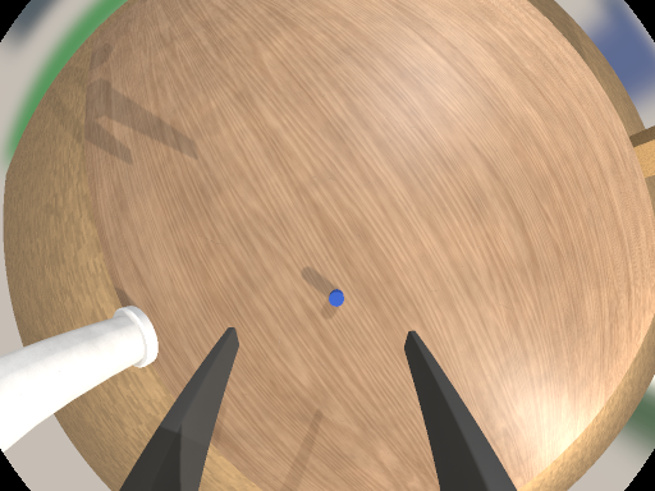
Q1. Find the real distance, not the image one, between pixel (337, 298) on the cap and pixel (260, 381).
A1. About 143 millimetres

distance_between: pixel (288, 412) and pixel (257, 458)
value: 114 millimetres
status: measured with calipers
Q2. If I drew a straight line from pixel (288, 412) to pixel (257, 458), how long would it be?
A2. 114 millimetres

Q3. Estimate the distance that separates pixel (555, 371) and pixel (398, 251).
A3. About 338 millimetres

